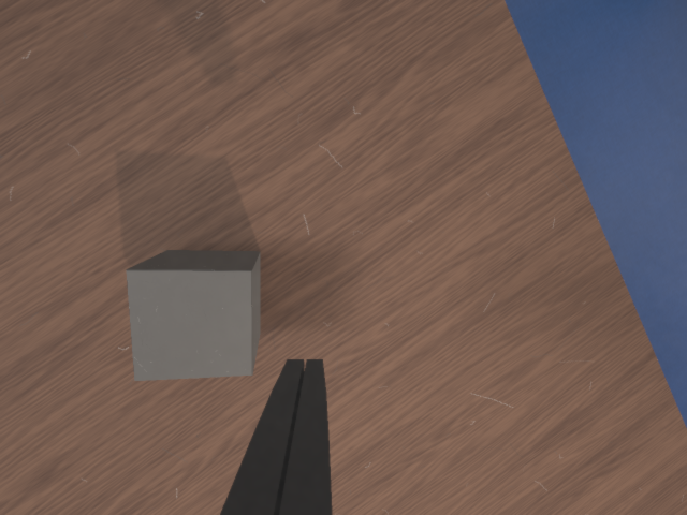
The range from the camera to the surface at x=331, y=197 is 199 millimetres.
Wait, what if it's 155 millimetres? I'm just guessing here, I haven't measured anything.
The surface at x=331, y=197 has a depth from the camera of 199 millimetres.
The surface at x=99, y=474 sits 206 millimetres from the camera.
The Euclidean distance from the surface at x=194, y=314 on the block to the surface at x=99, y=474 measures 153 millimetres.
